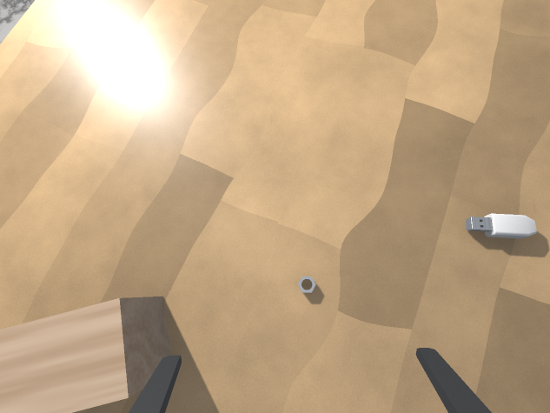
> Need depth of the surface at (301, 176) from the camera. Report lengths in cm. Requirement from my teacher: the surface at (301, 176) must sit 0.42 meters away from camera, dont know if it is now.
20.6
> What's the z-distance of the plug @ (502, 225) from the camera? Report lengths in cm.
17.7
